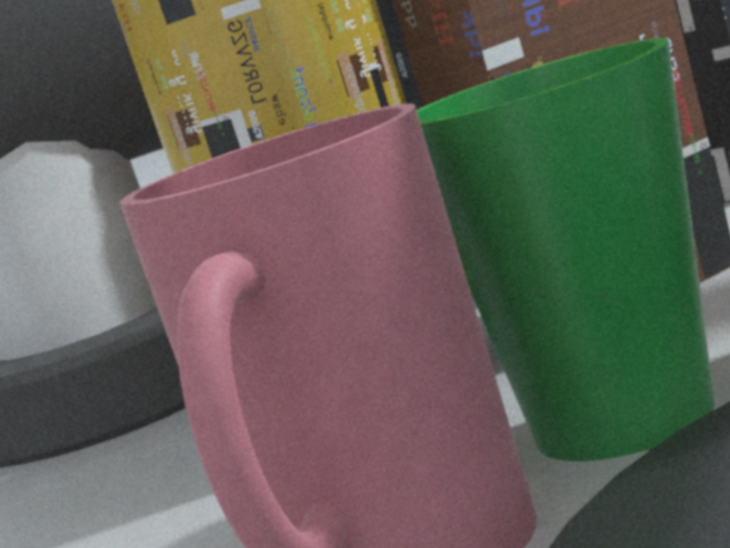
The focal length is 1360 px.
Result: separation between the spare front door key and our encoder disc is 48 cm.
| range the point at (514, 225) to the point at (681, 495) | 8 cm |
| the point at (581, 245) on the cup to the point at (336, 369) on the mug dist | 8 cm |
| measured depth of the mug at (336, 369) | 28 cm |
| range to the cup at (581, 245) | 32 cm |
